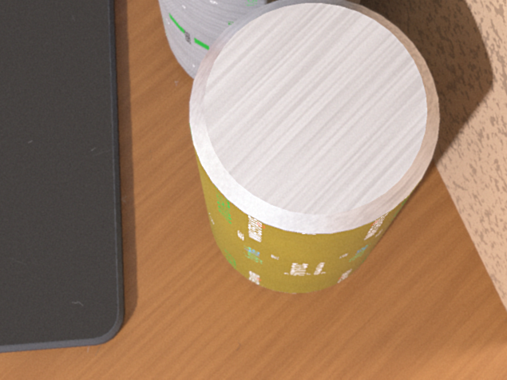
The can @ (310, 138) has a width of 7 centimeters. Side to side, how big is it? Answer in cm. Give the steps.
Actual size ≈ 7.0 cm, as given
There's nothing to calculate: the width is 7.0 cm.
